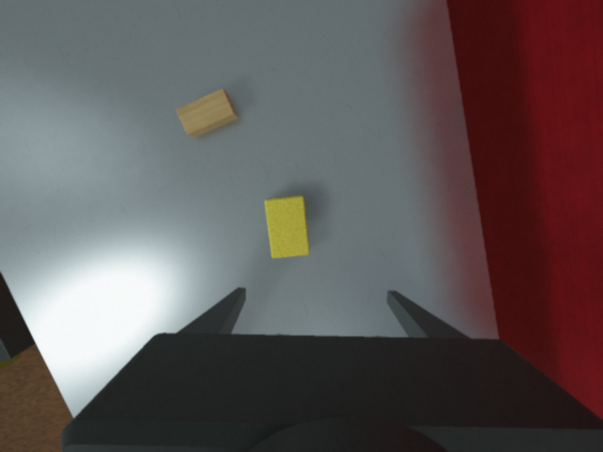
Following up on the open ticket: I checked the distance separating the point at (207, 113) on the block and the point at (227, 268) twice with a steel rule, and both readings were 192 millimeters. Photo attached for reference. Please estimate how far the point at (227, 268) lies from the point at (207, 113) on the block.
192 millimeters
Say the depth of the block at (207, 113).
288 millimeters
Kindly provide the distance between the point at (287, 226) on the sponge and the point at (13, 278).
382 millimeters
